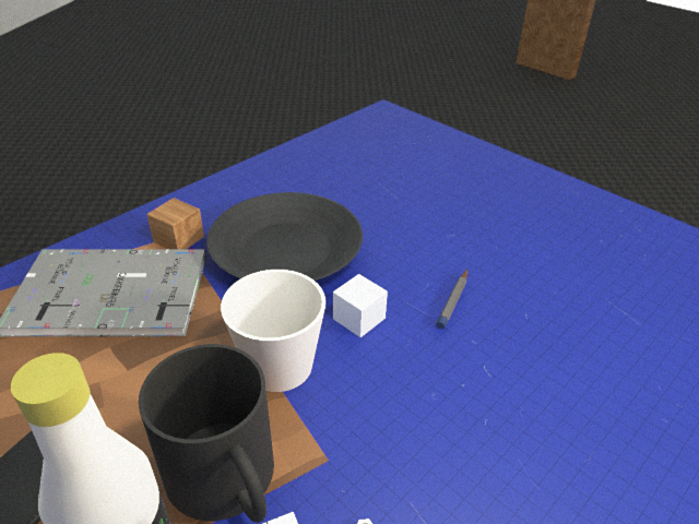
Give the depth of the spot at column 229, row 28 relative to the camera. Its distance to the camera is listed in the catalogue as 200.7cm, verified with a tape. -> 200.7cm
